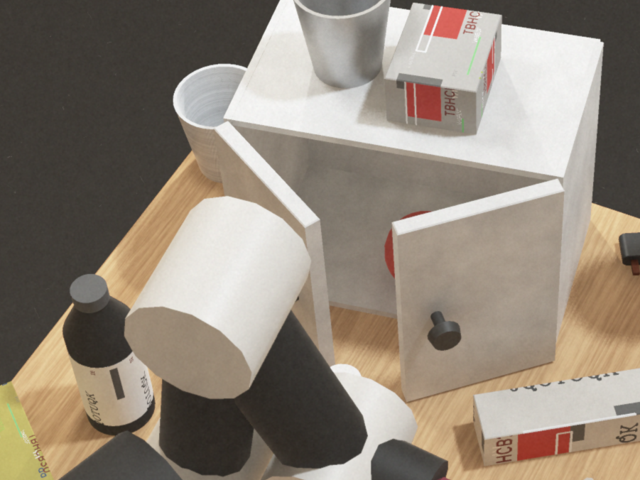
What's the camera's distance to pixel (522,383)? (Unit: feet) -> The distance between the lens and pixel (522,383) is 4.8 feet.
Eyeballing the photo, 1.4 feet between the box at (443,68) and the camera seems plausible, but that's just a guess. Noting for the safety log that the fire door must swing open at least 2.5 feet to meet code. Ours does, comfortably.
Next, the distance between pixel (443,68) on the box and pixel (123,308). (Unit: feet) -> The 3D distance between pixel (443,68) on the box and pixel (123,308) comes to 1.1 feet.
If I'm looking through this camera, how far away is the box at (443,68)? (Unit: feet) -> The distance from the camera to the box at (443,68) is 4.4 feet.
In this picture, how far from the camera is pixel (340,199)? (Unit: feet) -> The camera sees pixel (340,199) at a depth of 5.3 feet.
